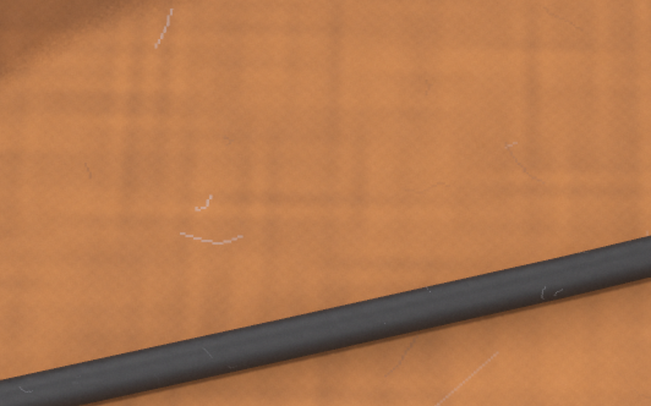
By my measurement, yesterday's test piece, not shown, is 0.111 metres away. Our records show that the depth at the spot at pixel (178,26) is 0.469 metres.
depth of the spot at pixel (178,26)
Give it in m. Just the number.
0.469

